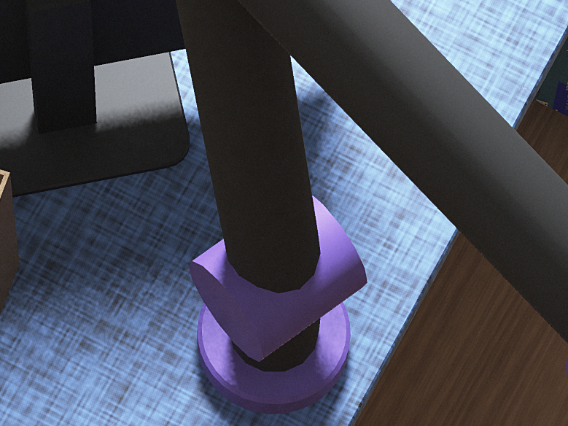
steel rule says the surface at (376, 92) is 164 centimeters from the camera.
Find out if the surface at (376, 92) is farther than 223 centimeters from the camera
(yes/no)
no
